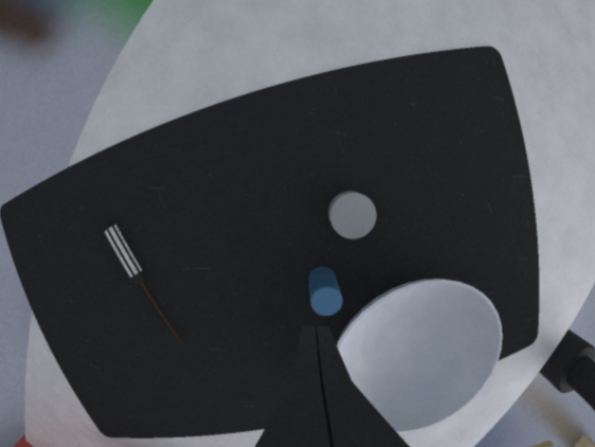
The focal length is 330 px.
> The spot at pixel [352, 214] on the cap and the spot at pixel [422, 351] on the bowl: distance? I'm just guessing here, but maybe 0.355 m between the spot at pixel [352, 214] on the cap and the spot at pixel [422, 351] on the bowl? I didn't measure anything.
roughly 0.189 m
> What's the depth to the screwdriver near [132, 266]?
About 0.314 m from the camera.
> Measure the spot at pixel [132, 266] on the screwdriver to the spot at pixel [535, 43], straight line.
I get 0.538 m.
